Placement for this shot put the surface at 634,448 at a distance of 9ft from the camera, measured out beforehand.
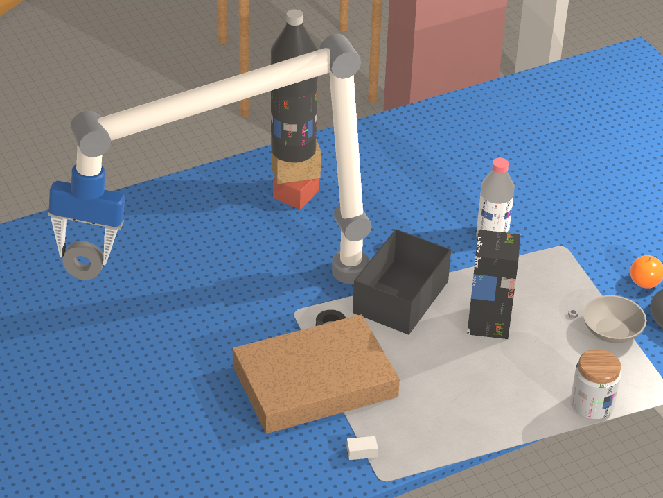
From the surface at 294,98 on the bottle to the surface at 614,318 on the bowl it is 1.7ft.
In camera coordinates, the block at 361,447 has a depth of 6.5ft.
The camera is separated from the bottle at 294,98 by 7.3ft.
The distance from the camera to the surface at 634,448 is 9ft.
